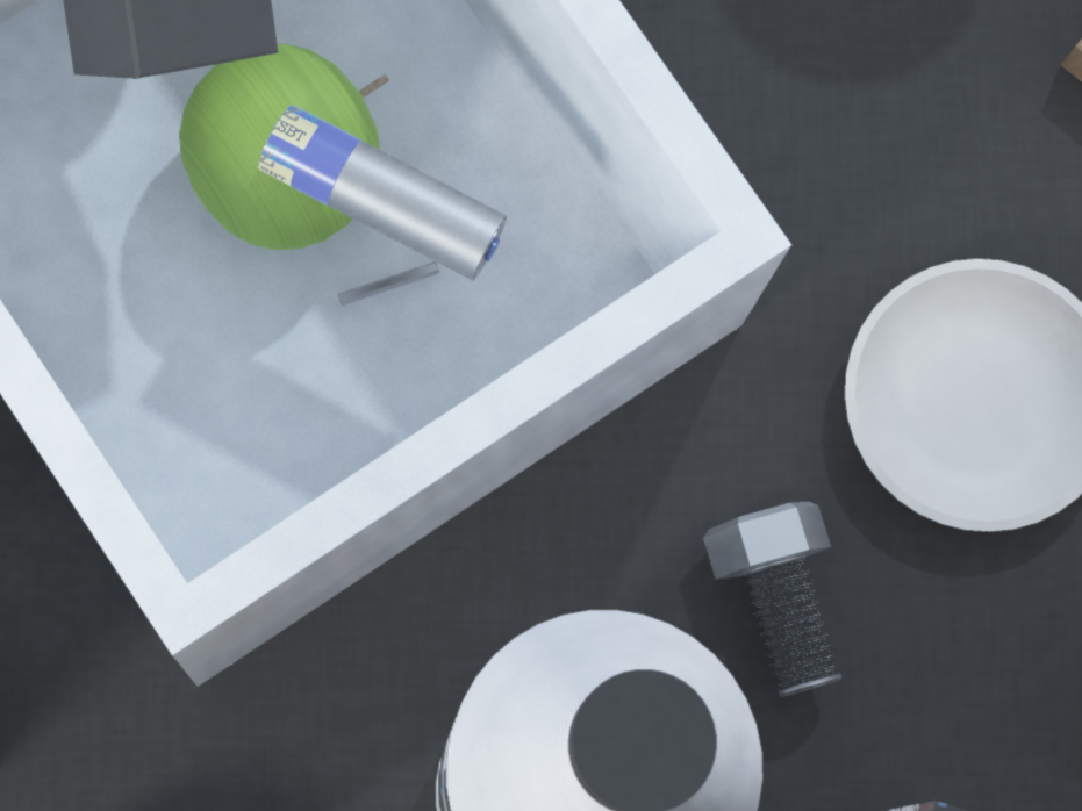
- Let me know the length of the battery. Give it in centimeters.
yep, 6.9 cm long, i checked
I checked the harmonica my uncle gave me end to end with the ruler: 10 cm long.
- The stated value is 6.9 cm.
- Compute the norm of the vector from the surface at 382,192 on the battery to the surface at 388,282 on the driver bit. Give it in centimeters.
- 7.7 cm
